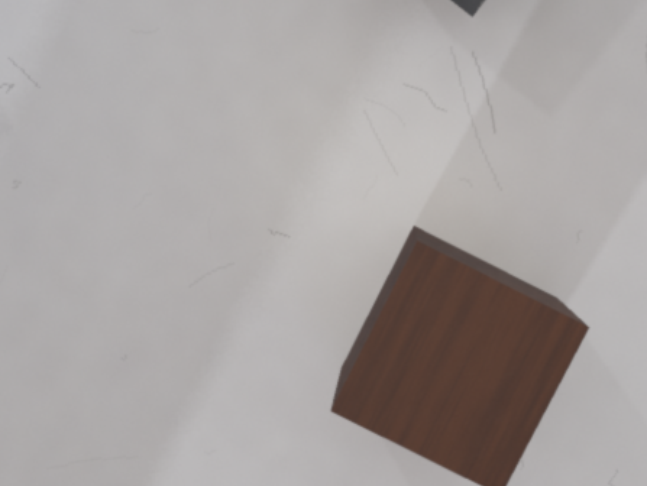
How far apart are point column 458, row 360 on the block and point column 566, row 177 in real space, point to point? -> Approximately 7.9 centimetres.
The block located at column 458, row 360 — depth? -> Approximately 25.7 centimetres.
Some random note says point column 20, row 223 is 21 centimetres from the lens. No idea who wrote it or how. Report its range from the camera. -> Approximately 31.4 centimetres.
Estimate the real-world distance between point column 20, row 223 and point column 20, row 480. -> Approximately 8.3 centimetres.
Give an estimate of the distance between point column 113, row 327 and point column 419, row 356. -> Approximately 10.9 centimetres.
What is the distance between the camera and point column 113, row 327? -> Approximately 31.5 centimetres.
